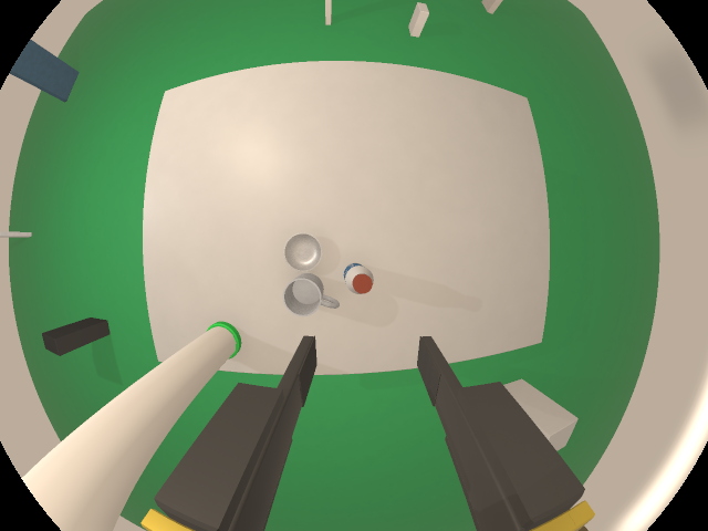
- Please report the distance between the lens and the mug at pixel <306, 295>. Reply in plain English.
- I'd estimate 51.4 cm.
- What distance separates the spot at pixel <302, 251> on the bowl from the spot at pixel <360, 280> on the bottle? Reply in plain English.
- roughly 18.7 cm
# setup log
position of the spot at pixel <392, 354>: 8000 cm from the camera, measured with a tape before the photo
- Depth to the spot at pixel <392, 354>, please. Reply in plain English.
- Roughly 54.2 cm. The 8000 cm figure must have the wrong number or unit.
